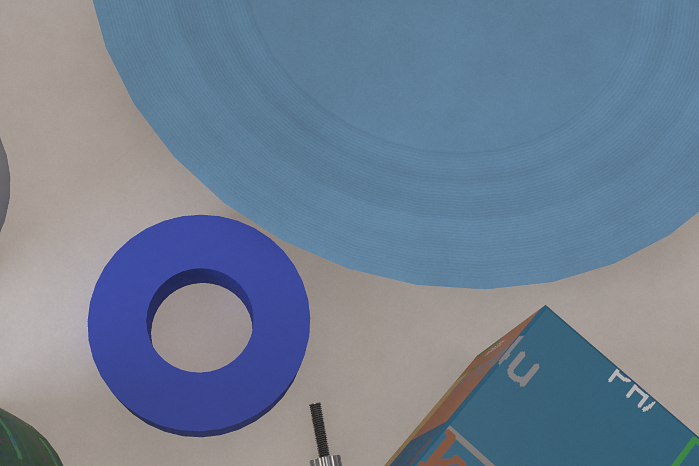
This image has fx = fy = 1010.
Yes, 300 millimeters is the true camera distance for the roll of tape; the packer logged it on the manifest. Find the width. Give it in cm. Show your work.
Distance from the camera = 30.0 cm, as given
Edges: (121, 402), (278, 246)
Apparent span = sqrt((278 - 121)^2 + (402 - 246)^2) = 221 px
Actual span = distance from the camera * apparent span / focal length = 30.0 * 221 / 1010 = 6.6 cm
